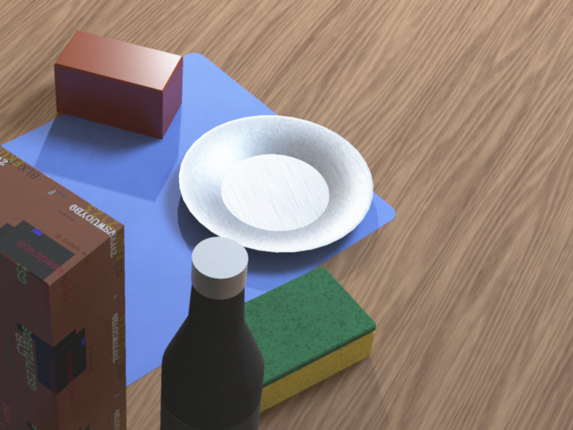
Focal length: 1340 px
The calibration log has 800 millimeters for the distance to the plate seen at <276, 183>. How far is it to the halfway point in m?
0.4 meters
